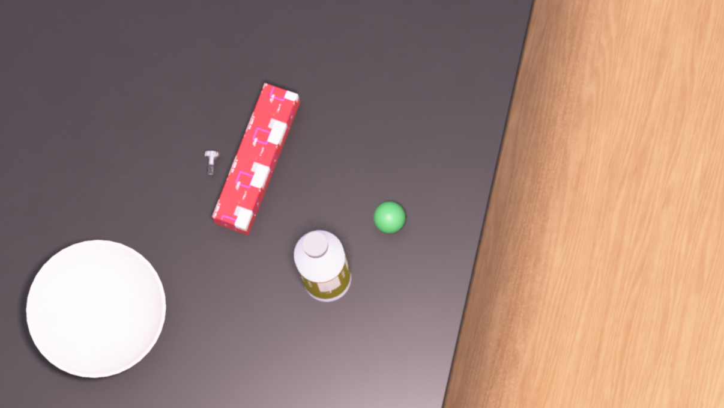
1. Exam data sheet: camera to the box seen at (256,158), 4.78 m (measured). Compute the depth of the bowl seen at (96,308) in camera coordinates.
~4.78 m
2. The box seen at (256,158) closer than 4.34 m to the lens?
no
